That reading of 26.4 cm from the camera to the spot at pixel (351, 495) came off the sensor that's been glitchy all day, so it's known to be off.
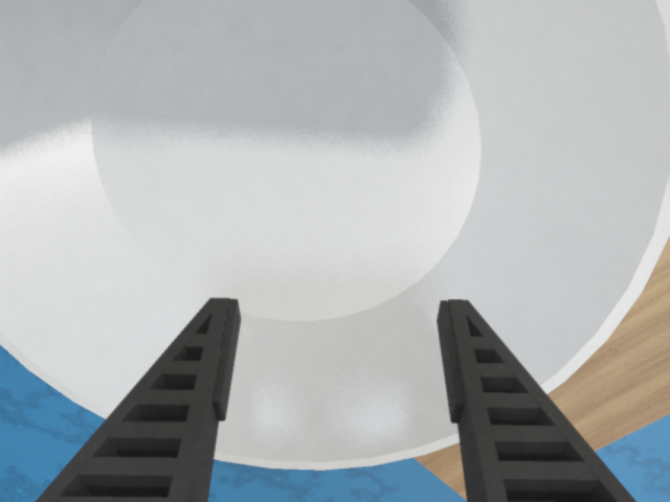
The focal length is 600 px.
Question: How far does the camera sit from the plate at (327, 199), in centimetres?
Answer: 13.9 cm or so.

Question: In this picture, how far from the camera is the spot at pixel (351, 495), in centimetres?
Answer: 20 cm or so.

